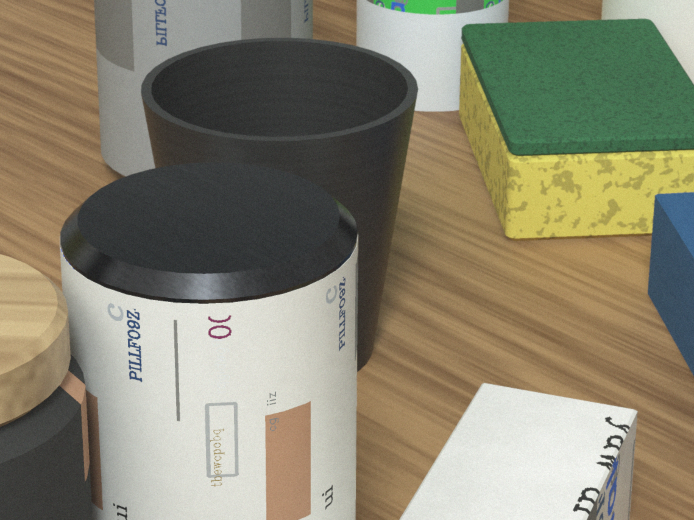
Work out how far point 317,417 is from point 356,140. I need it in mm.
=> Measured in 3D, the distance from point 317,417 to point 356,140 is 153 millimeters.
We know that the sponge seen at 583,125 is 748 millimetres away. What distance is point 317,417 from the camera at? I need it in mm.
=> The camera sees point 317,417 at a depth of 484 millimeters.
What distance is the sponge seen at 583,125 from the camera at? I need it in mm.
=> The z-distance from the camera to the sponge seen at 583,125 is 748 millimeters.
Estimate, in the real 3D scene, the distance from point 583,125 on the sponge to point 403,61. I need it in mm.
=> A straight line from point 583,125 on the sponge to point 403,61 would be 122 millimeters long.
